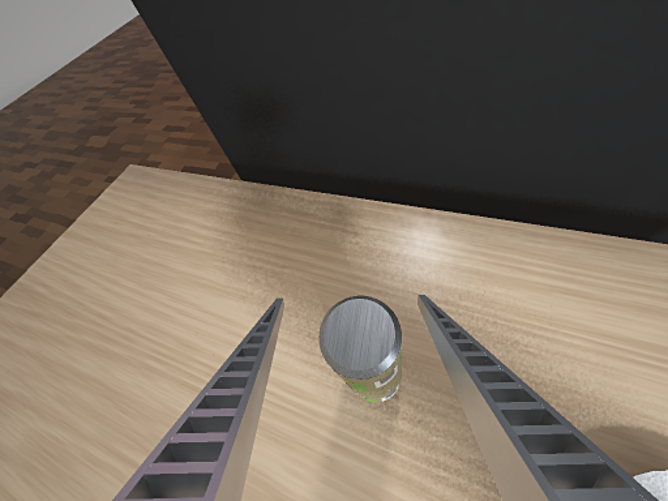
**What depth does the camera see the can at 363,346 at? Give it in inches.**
I'd estimate 7 inches.

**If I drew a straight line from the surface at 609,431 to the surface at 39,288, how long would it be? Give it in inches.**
Looks like 28 inches.

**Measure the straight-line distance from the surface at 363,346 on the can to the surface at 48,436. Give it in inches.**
15.3 inches

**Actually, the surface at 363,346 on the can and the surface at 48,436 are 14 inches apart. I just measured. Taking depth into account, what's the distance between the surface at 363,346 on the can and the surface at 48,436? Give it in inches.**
No need to estimate: it's 14 inches.

